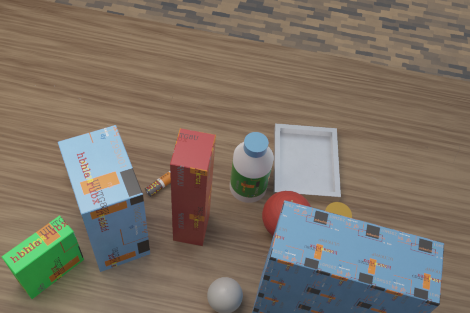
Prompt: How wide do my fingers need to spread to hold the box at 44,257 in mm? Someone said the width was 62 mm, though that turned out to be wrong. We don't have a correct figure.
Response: approximately 78 mm

